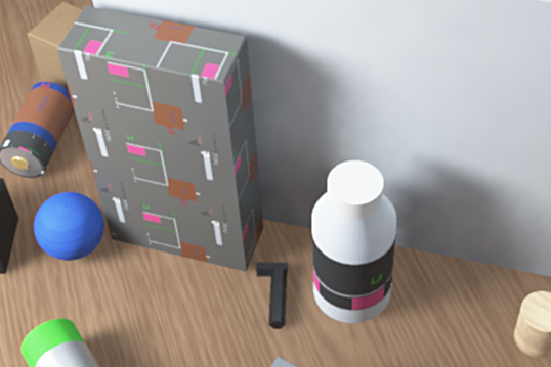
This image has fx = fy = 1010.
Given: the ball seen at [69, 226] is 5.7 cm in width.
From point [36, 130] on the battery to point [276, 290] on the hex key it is 27.5 cm.
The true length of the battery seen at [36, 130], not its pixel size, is 9.5 cm.
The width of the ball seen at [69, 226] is 5.7 cm.
